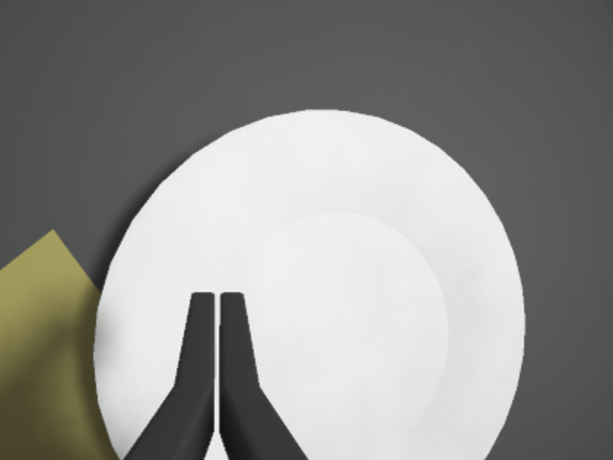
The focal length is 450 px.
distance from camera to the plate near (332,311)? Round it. 0.22 metres
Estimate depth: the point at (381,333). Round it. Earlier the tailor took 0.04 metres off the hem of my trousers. 0.23 metres
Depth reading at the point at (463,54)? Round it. 0.28 metres
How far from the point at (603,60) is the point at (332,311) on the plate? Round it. 0.38 metres
